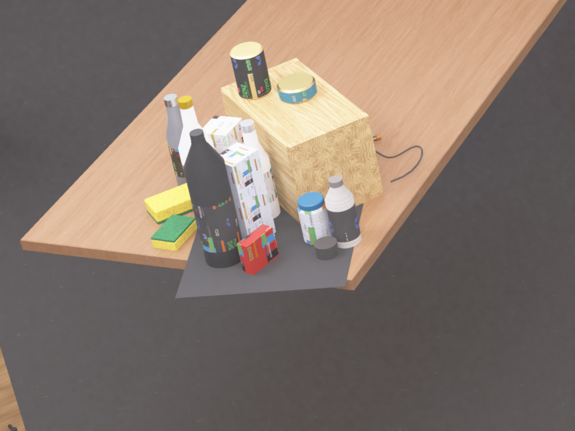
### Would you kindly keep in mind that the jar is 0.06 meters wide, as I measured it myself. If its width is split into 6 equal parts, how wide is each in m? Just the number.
0.01

